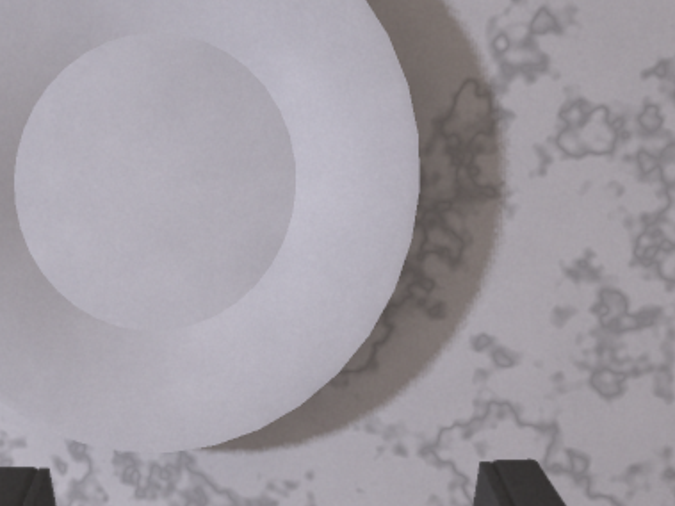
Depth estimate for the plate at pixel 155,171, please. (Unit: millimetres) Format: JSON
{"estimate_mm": 223}
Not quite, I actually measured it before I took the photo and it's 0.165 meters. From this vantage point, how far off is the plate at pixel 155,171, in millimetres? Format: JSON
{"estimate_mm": 165}
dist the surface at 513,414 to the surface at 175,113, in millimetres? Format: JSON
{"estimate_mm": 104}
